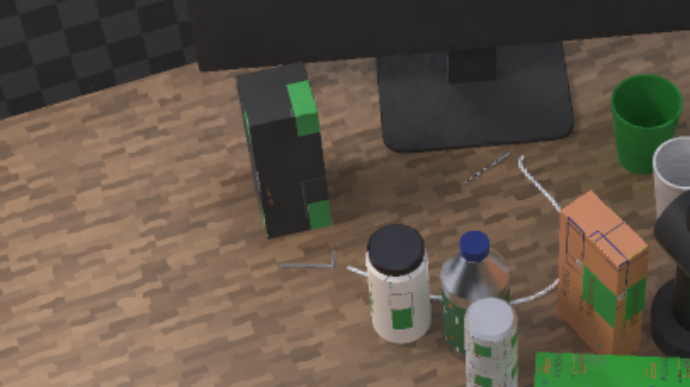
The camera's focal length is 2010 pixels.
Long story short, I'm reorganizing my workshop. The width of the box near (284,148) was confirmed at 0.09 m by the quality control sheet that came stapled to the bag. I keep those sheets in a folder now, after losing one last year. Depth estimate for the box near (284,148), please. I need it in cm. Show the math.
Physical size = 9.0 cm, as given
Edges: (251, 156), (319, 144)
Size in the image = √((319 - 251)² + (156 - 144)²) = 69 px
Distance from the camera = focal length · physical size / size in the image = 2010 · 9.0 / 69 = 262.2 cm
